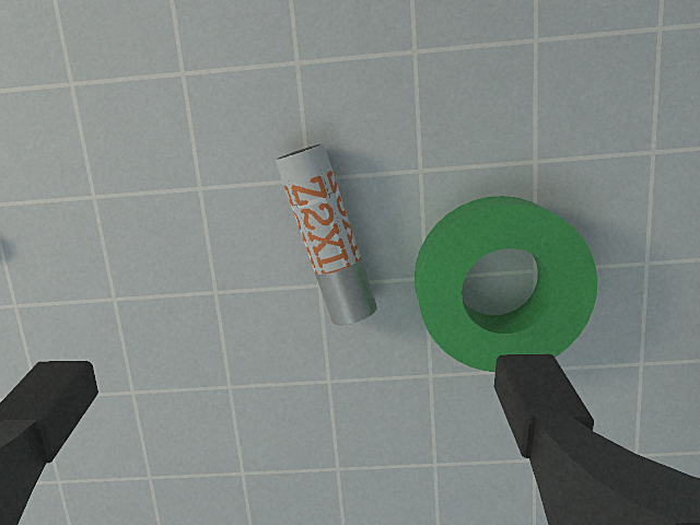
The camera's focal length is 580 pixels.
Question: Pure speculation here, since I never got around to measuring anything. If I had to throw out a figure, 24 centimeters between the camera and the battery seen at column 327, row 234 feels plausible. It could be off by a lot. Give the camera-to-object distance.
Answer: around 20.5 centimeters

